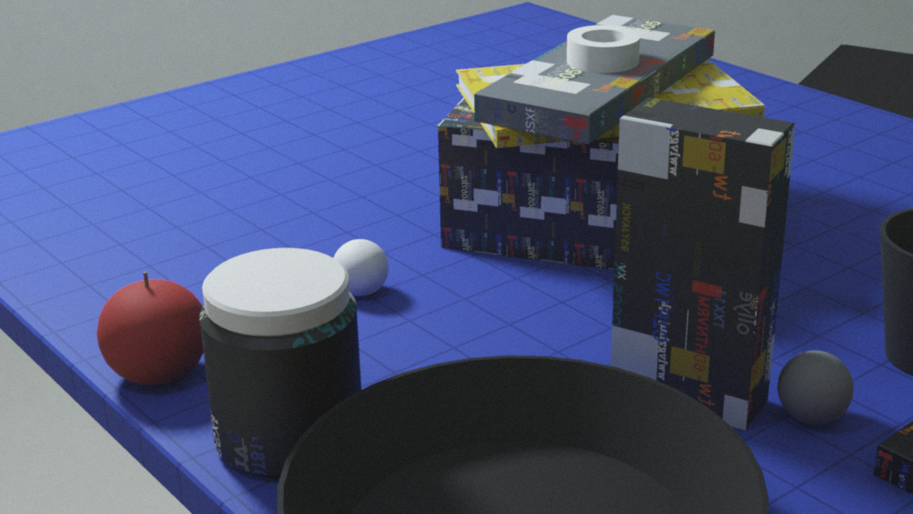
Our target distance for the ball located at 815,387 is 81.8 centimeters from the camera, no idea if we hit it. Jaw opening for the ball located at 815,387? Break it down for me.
Distance from the camera ≈ 76.5 cm
Opposite edges: (788, 361), (842, 414)
Size in pixels = √((842 - 788)² + (414 - 361)²) = 76 px
Focal length ≈ 1340 px
True size = distance from the camera × size in pixels / focal length = 76.5 × 76 / 1340 = 4.3 cm
